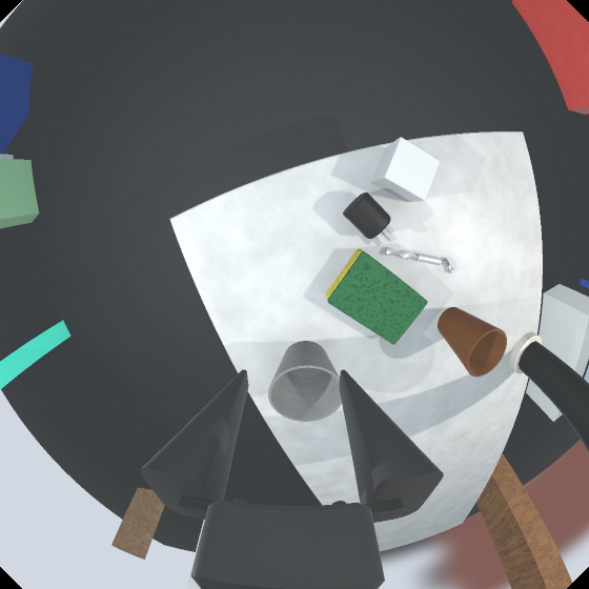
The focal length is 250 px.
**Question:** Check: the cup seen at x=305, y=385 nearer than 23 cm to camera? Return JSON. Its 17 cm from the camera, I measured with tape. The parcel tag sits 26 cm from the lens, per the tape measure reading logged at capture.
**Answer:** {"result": true}

